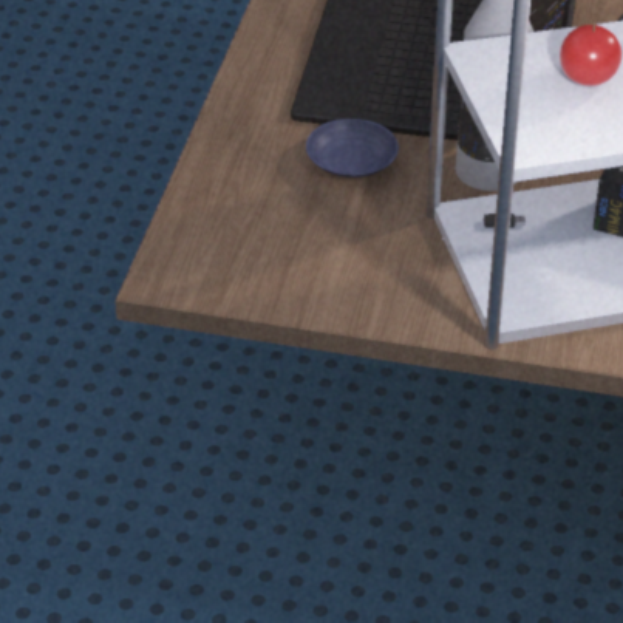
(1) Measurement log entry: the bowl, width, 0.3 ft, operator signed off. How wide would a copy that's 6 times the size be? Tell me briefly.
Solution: Going by the figure you gave, it's 1.8 ft.
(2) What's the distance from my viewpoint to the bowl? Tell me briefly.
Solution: The distance between the lens and the bowl is 6.5 ft.
